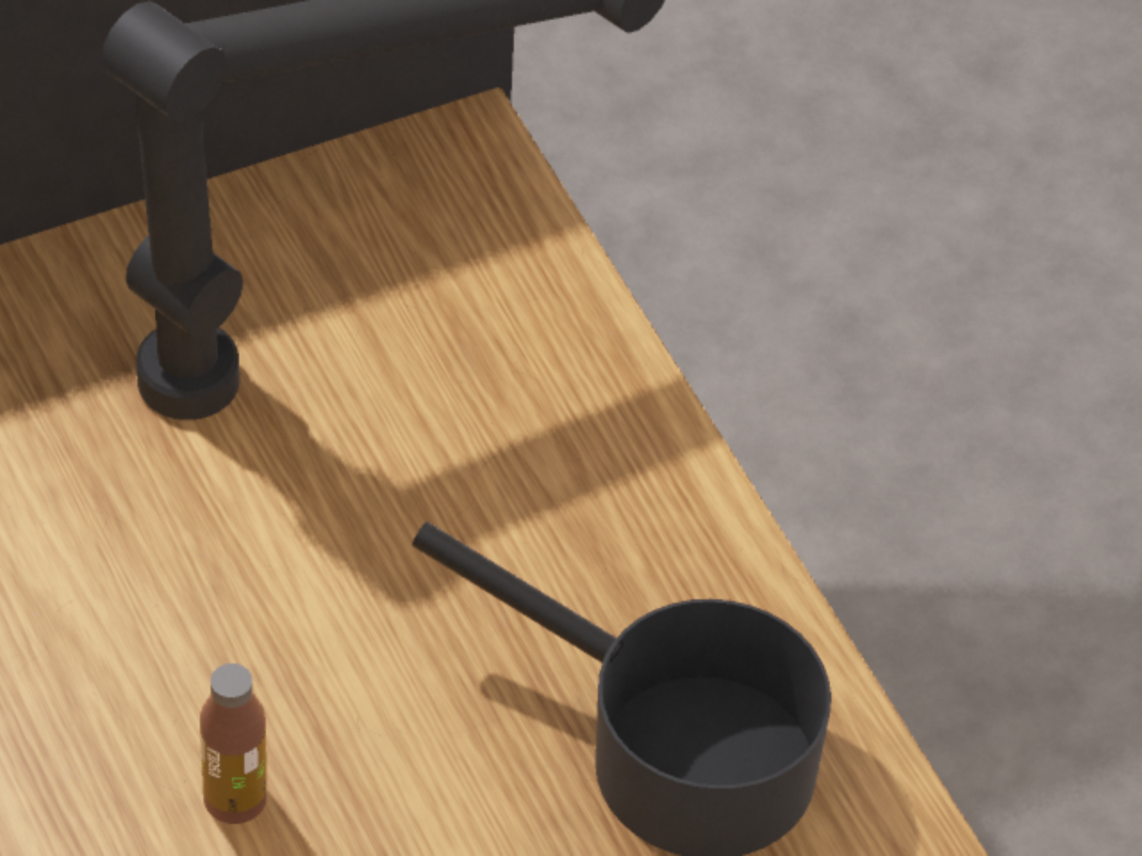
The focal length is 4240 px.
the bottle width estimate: 0.04 meters
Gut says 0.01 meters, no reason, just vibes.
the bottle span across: 0.04 meters
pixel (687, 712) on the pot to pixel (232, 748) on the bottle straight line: 0.36 meters
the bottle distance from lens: 3.05 meters
